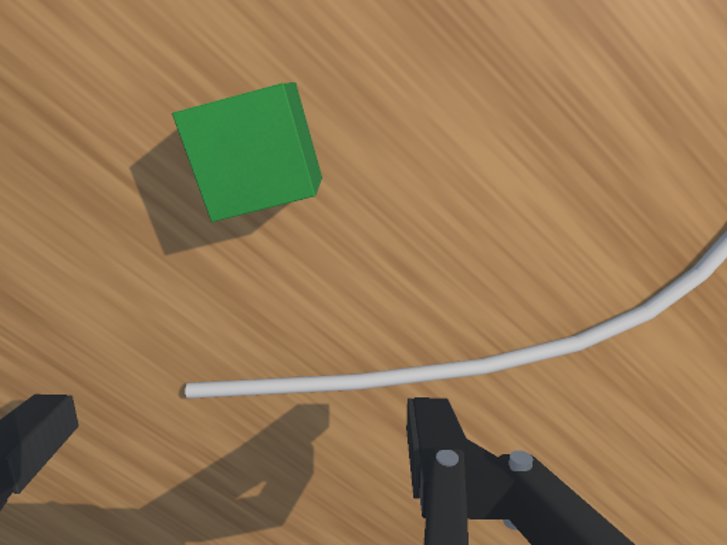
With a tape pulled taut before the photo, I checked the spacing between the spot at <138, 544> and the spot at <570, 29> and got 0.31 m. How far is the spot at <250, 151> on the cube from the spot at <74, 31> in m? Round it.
approx. 0.09 m
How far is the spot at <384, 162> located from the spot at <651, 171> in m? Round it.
approx. 0.11 m
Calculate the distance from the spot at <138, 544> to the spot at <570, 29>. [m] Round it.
0.31 m
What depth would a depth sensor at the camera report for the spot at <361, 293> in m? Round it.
approx. 0.22 m
